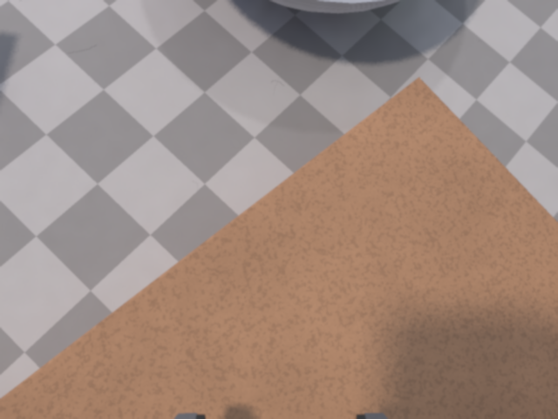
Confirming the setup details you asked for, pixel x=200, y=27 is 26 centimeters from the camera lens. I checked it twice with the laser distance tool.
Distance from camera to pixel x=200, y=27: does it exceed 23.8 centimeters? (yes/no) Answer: yes
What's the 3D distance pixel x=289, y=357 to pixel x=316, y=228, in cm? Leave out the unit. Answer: 4.9
